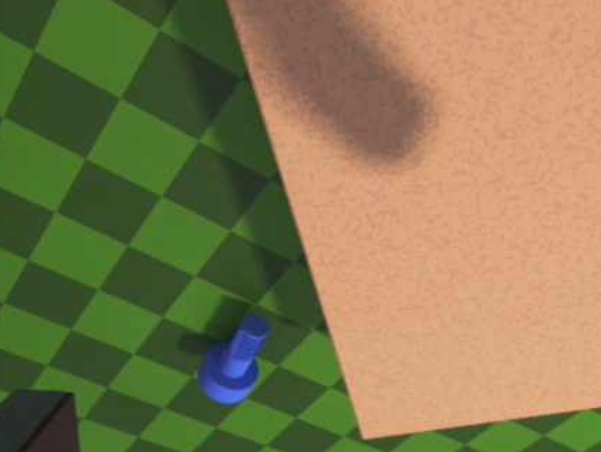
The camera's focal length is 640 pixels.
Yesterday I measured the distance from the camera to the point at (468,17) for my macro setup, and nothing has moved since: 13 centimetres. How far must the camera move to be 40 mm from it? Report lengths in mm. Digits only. 90
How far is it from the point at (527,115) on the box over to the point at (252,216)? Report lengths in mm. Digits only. 111
